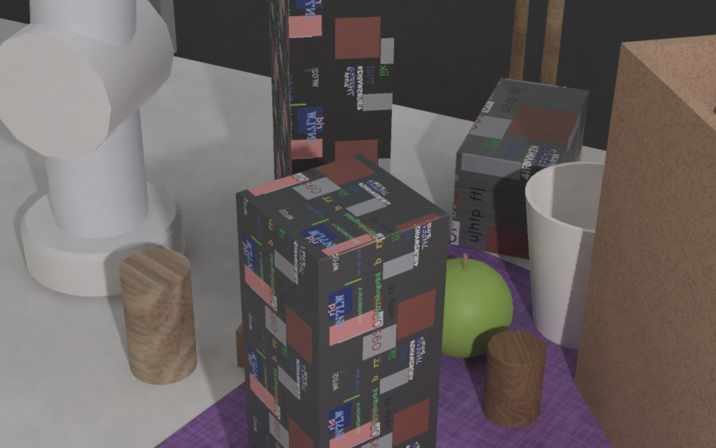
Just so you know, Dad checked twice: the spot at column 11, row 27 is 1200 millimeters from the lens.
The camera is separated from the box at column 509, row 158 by 805 millimeters.
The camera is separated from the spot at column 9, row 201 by 900 millimeters.
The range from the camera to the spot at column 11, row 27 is 1200 millimeters.
